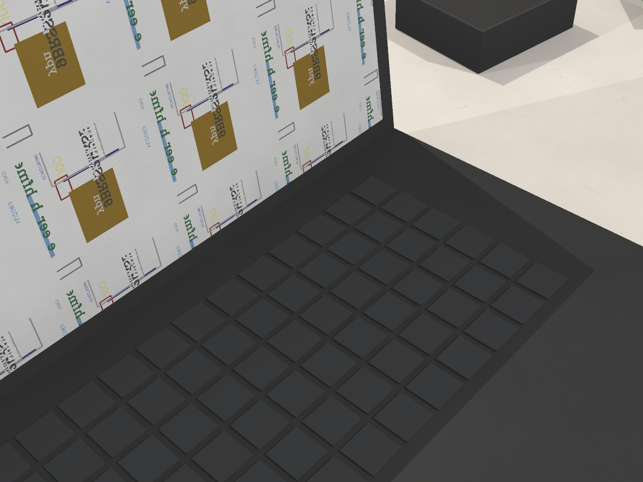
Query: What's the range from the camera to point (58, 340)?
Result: 34.5 cm.
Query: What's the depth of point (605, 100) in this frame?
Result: 49.1 cm.
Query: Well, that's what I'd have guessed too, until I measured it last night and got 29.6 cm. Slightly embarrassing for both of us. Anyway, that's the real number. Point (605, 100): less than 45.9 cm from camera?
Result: Yes.
